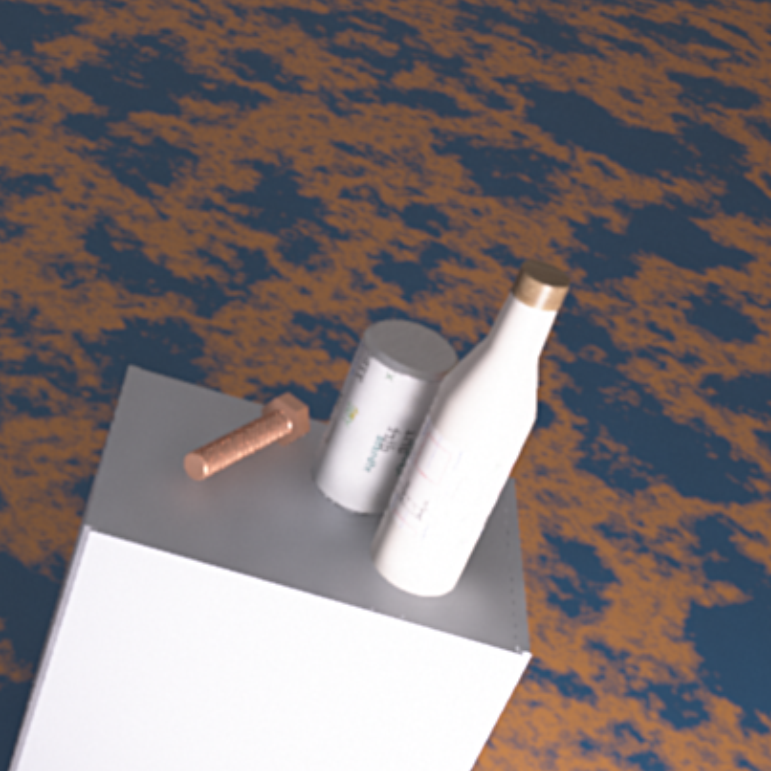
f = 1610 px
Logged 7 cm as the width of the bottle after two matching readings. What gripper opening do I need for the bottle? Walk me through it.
Real span ~ 7.0 cm (from the question)
So the width is 7.0 cm.
